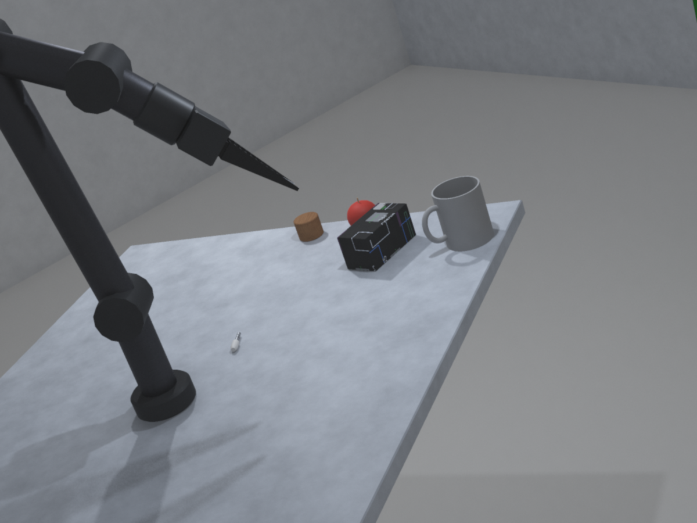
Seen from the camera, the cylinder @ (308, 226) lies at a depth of 7.6 ft.
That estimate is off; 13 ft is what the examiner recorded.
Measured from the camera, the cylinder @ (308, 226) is 13 ft away.
